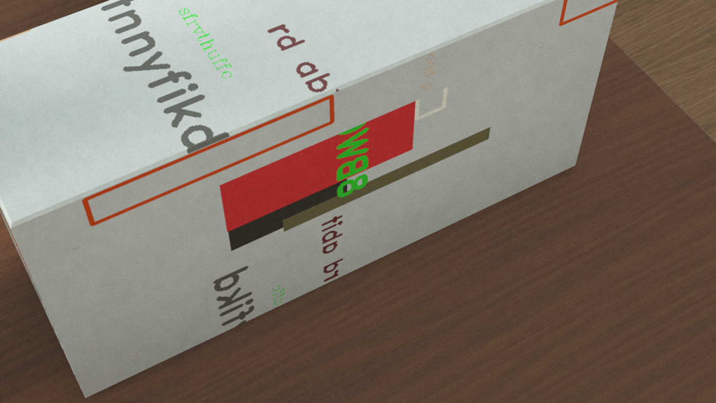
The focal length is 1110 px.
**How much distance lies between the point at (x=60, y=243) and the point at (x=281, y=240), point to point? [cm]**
7.1 cm.

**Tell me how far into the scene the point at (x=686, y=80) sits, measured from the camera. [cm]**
137.3 cm.

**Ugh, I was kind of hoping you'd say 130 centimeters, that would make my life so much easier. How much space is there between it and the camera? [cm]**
137.3 cm.

